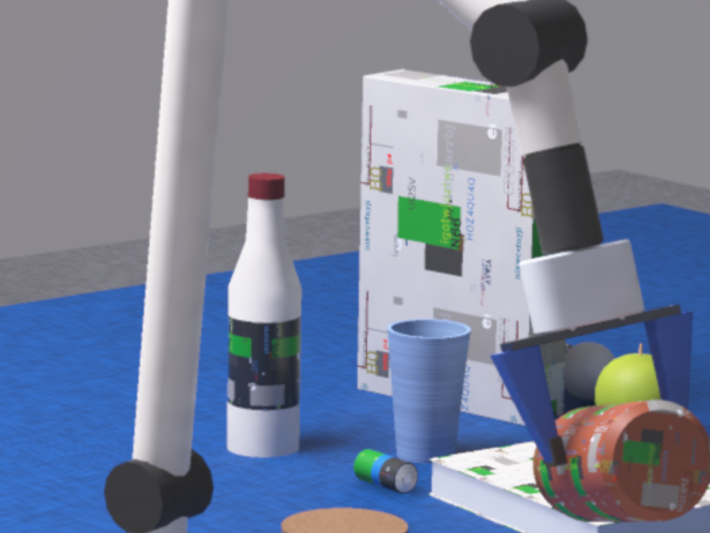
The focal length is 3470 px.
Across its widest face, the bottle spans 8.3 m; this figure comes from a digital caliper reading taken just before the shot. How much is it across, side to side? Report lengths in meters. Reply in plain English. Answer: I think there's been a mix-up: it looks like 0.06 m, not 8.3 m.
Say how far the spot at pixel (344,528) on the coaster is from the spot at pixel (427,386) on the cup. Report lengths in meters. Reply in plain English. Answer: Looks like 0.22 m.
